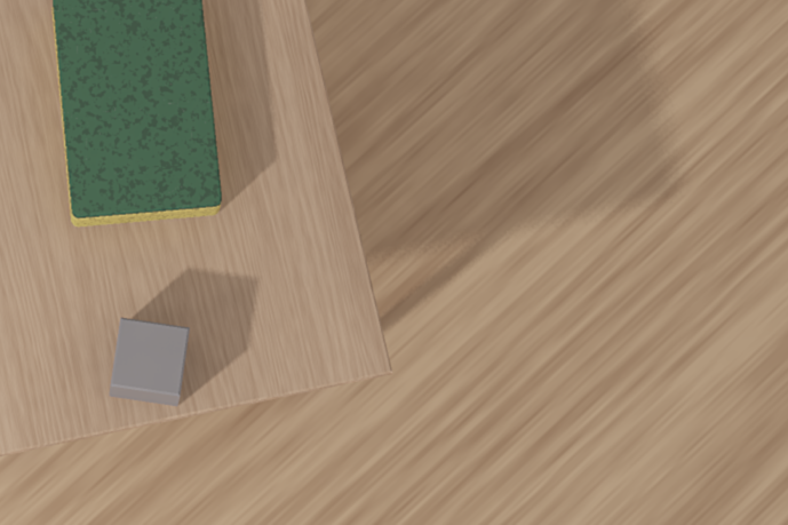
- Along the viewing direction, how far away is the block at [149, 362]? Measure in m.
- 1.76 m.
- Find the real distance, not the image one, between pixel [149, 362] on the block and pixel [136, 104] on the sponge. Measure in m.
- 0.13 m.
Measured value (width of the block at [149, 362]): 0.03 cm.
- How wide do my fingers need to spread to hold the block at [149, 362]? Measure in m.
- That 0.03 cm doesn't fit this picture. I'd estimate 0.03 m.
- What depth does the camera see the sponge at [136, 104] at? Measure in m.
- 1.8 m.
